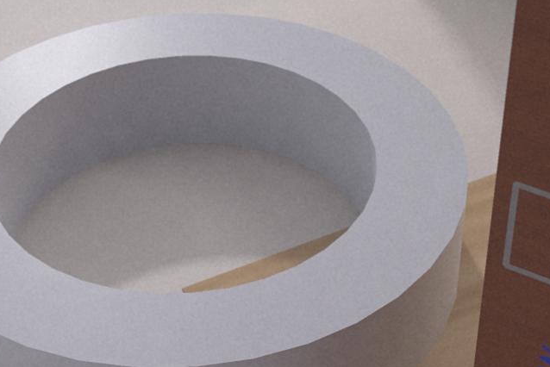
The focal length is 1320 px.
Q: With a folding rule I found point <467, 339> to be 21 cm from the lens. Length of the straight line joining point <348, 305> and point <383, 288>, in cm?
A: 0.6 cm
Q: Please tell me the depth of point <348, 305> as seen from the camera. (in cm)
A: 18.8 cm
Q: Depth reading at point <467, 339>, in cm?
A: 21 cm
